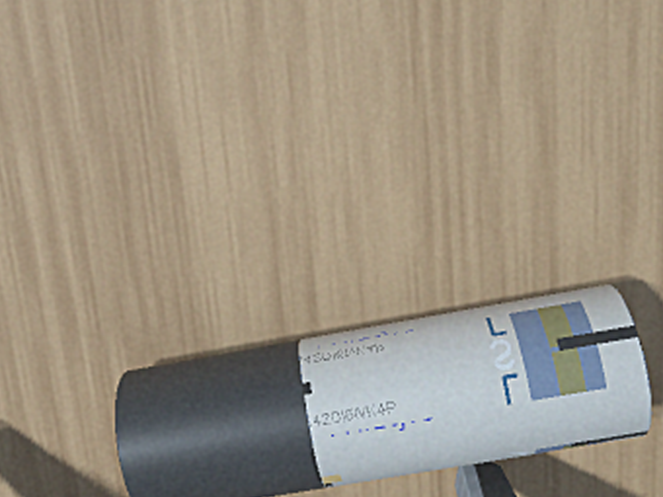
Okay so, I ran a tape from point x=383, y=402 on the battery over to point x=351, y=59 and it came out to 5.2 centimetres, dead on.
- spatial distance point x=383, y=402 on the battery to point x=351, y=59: 5.2 centimetres
